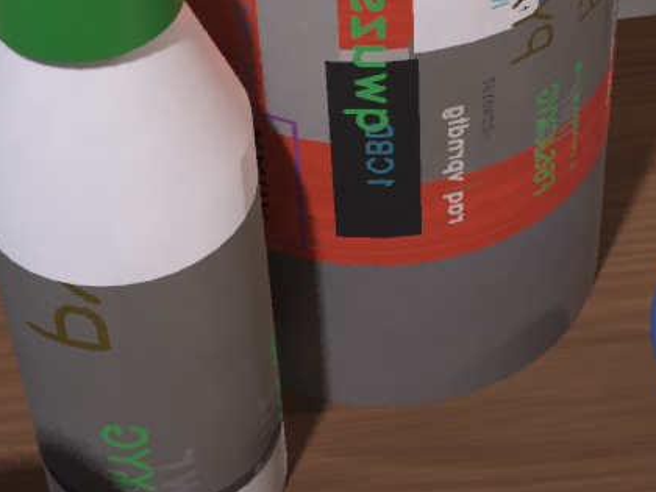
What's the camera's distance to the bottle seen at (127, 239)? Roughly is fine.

Roughly 12 inches from the viewpoint.

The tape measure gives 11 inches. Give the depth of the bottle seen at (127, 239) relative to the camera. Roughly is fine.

Depth: 11 inches.

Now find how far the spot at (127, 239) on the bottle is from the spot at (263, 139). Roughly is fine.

I get 2 inches.

